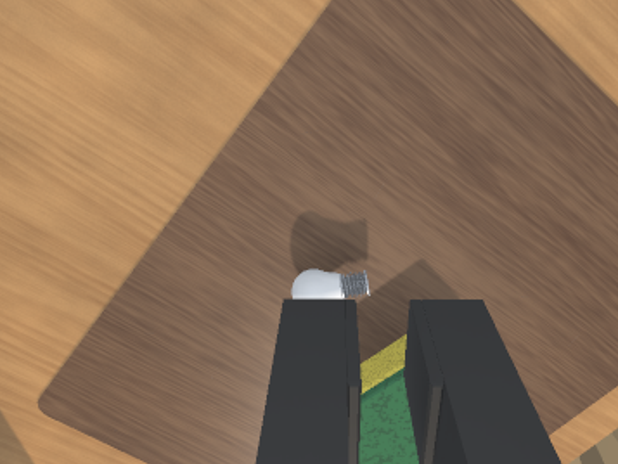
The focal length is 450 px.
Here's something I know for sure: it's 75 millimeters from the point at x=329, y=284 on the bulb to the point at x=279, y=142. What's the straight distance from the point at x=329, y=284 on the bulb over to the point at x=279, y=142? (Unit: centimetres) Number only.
7.5

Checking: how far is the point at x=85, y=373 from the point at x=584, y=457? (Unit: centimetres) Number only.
61.5

